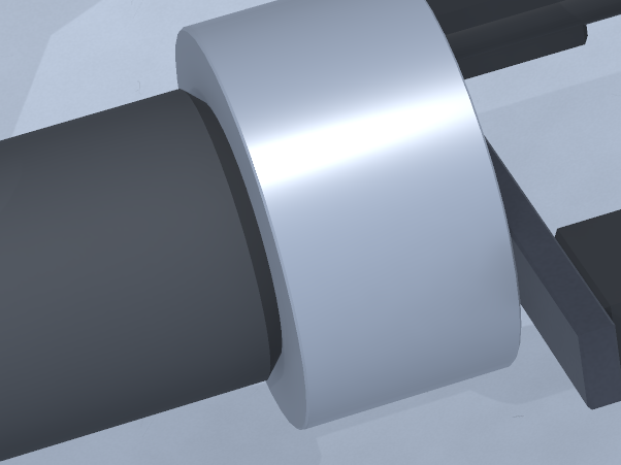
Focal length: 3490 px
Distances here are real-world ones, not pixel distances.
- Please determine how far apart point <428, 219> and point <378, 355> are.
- 1 inch
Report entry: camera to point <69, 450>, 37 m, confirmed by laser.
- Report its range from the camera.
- About 37 inches, going by the photo. Is 37 m a typo?
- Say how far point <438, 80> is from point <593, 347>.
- 2 inches
